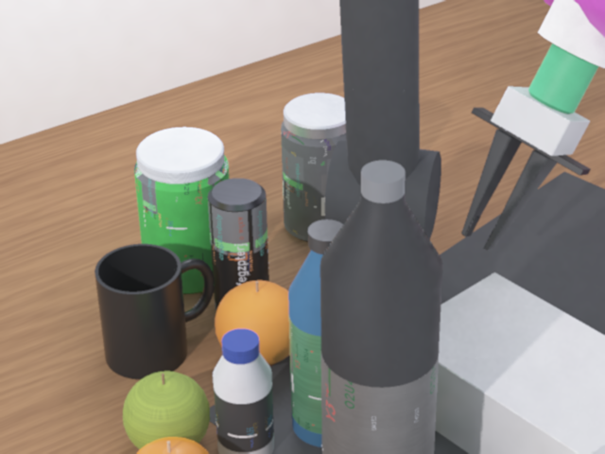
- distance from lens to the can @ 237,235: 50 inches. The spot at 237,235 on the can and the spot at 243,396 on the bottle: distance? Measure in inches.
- roughly 7.5 inches
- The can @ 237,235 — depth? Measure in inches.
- 50 inches
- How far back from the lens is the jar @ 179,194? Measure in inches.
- roughly 51.1 inches
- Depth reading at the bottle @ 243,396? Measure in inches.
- roughly 44.5 inches
